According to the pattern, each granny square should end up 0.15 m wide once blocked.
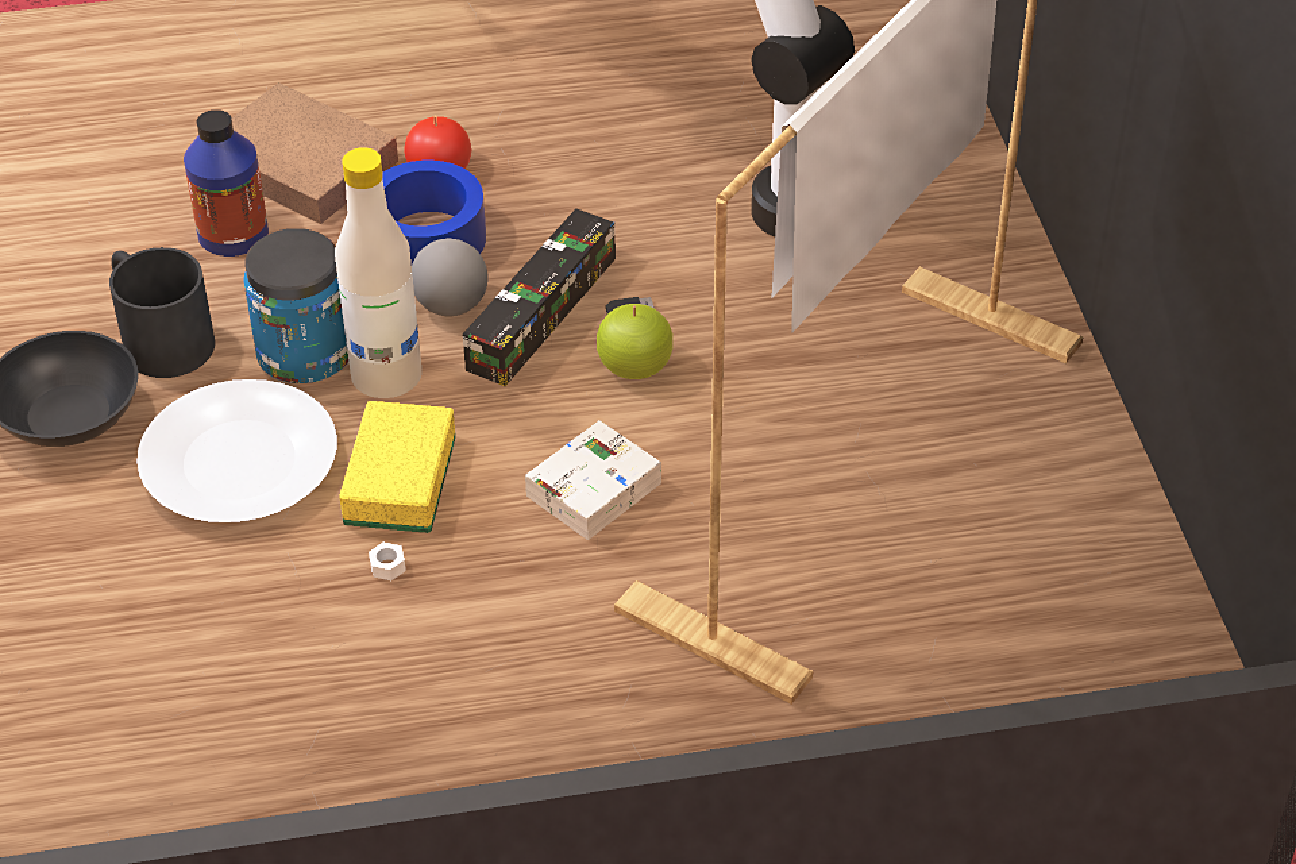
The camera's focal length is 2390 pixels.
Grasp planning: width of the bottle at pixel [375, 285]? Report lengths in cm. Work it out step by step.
Depth ≈ 191.5 cm
Endpoints: (337, 277), (411, 268)
Apparent span = sqrt((411 - 337)^2 + (277 - 268)^2) = 75 px
True span = depth * apparent span / focal length = 191.5 * 75 / 2390 = 6.0 cm
